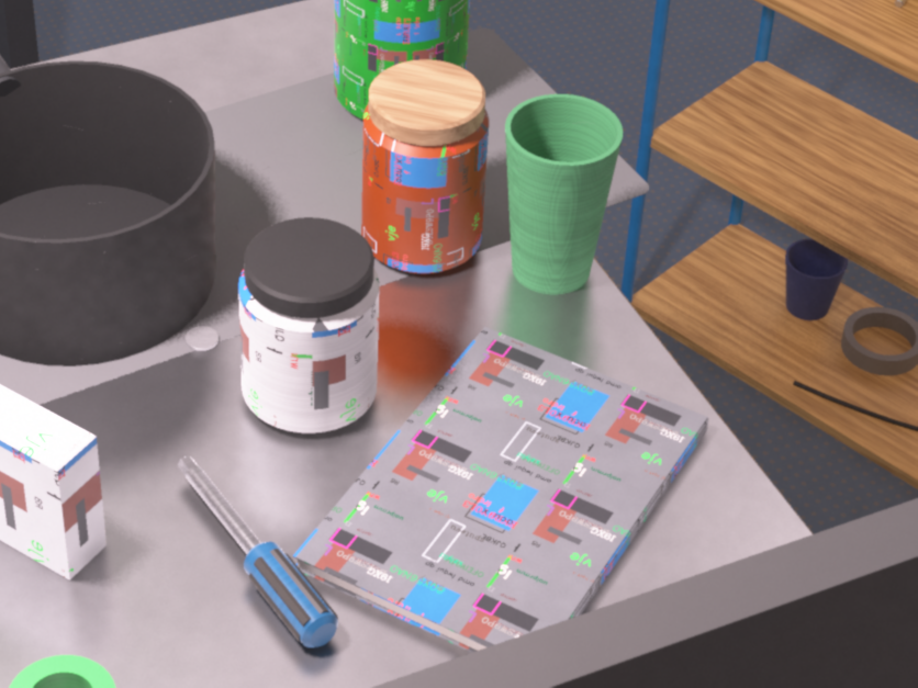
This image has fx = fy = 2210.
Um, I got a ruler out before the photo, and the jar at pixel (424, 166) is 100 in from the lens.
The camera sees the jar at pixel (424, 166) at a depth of 100 in.
